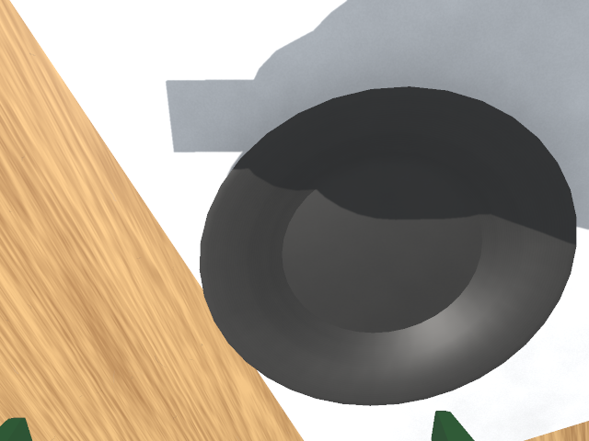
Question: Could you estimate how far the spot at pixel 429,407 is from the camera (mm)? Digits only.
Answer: 299

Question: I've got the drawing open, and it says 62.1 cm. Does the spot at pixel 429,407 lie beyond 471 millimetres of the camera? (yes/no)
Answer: Yes.

